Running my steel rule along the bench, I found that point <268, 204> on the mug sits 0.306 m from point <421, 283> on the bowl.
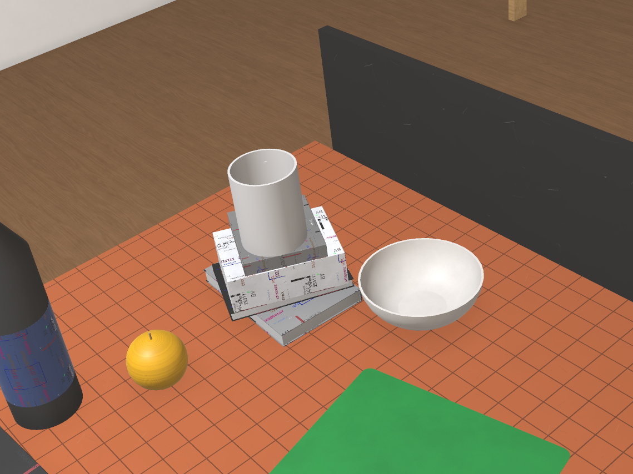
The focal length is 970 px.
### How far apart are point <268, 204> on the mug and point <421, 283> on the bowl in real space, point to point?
0.306 m

